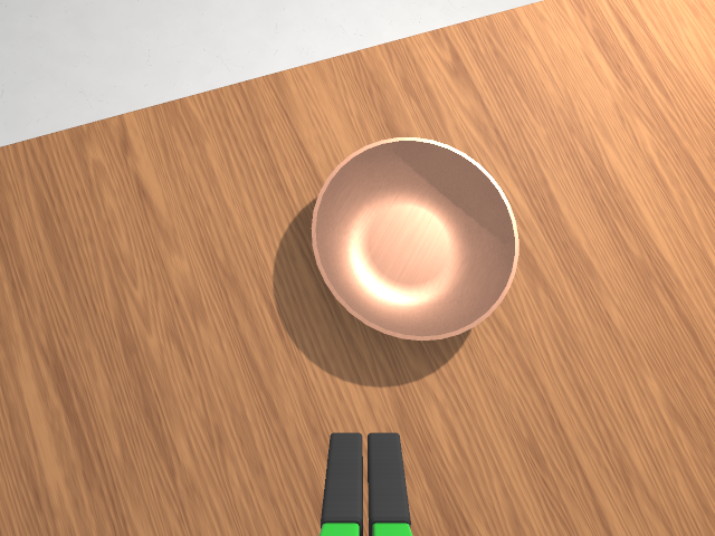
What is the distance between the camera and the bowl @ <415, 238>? 35.2 centimetres
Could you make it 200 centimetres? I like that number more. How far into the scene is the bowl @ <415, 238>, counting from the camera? 35.2 centimetres
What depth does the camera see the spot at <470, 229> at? 35.5 centimetres
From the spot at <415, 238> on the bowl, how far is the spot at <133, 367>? 22.6 centimetres
